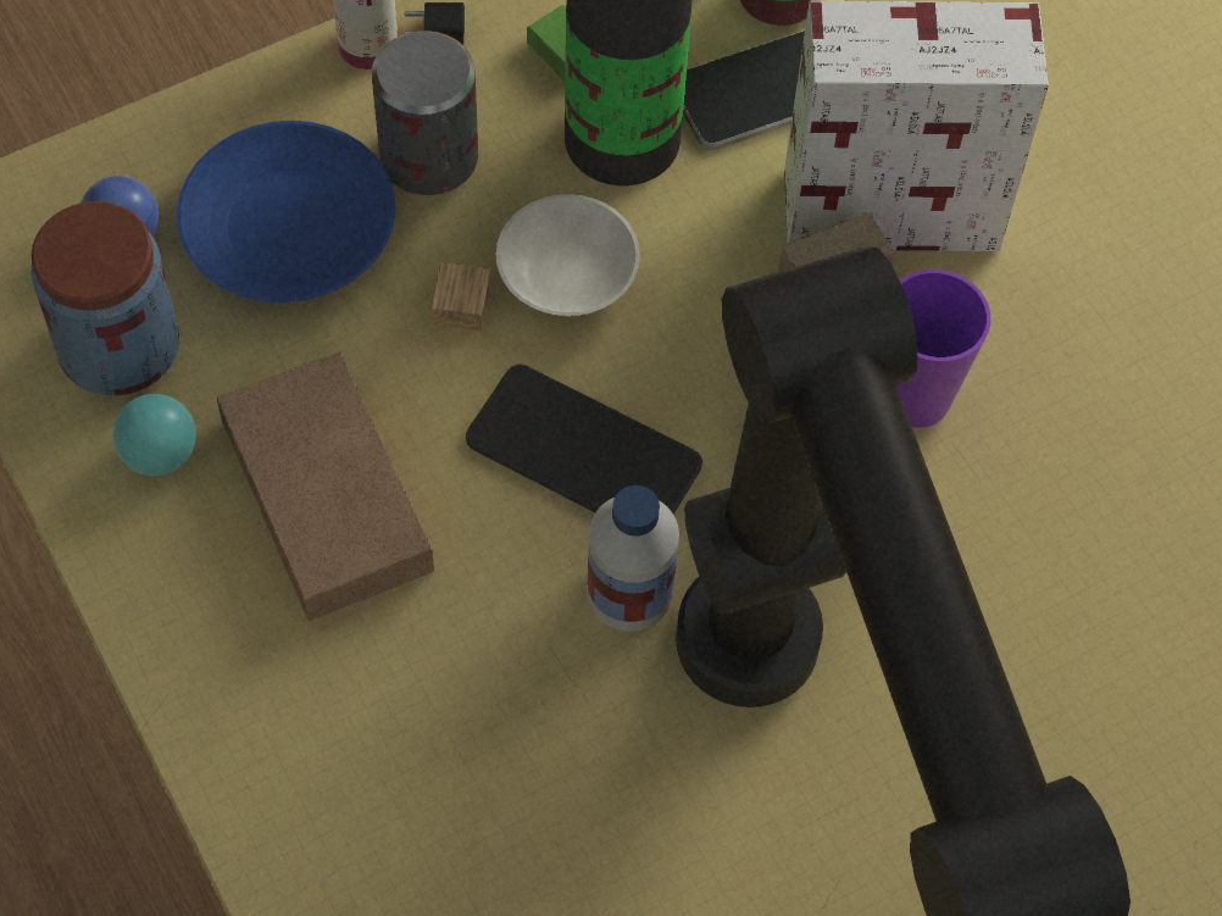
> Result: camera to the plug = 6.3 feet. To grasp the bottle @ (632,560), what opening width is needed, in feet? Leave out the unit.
0.2
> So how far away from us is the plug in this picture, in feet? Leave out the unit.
6.3
